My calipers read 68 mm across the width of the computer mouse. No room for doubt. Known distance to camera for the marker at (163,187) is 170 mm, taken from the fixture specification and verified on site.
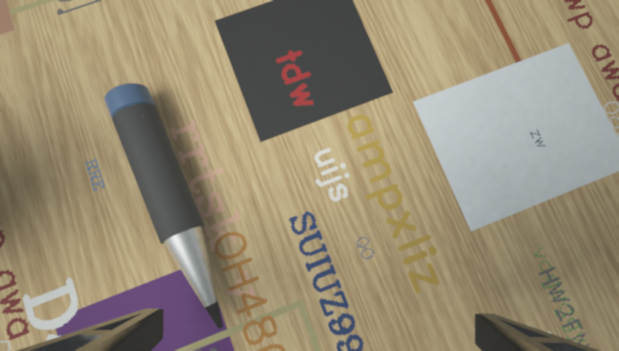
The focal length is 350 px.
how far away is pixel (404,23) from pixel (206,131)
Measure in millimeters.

130 mm

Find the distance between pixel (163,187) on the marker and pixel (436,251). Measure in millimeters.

143 mm

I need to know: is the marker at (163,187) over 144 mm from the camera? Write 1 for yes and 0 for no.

1

